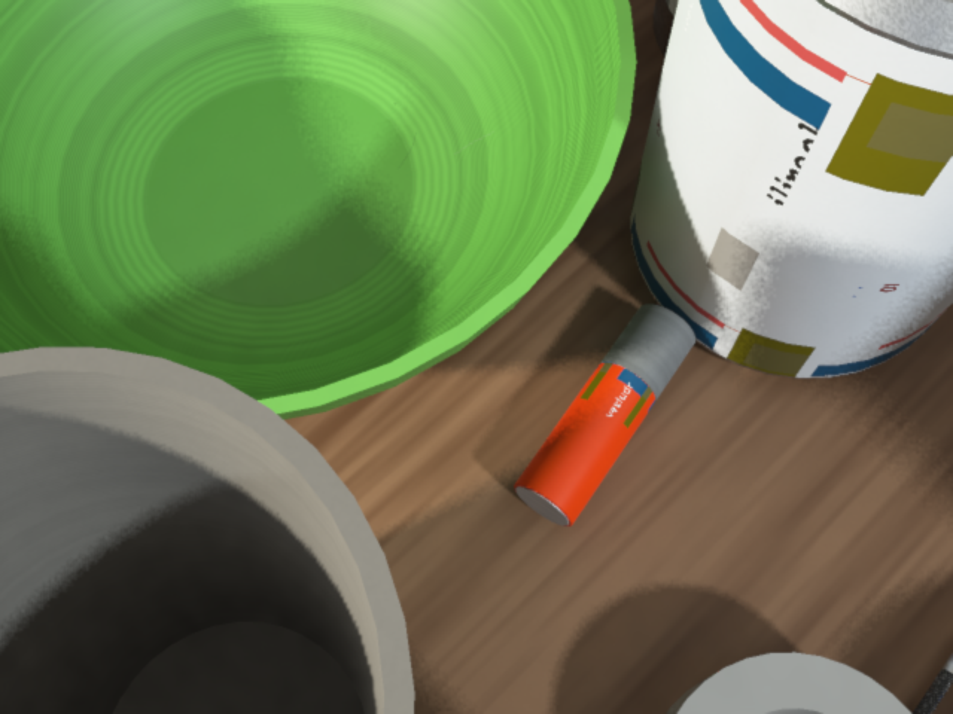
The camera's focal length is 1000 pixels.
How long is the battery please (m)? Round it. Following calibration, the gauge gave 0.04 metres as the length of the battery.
0.04 metres
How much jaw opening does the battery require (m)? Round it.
0.01 metres
